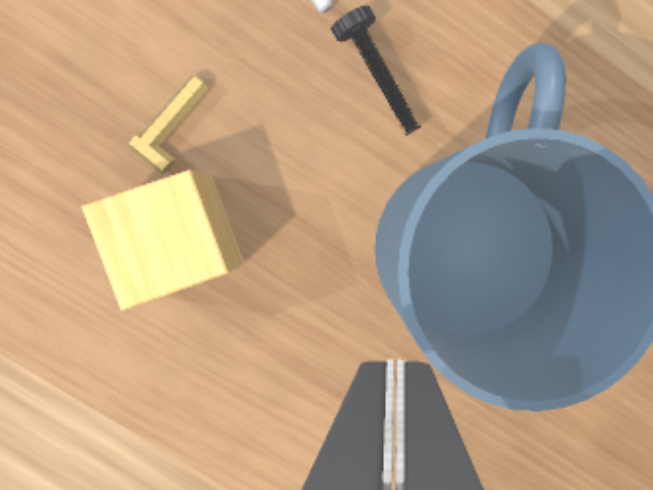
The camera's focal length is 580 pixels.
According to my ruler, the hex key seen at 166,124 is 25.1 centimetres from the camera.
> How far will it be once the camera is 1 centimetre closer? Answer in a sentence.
That comes to 24.1 centimetres.
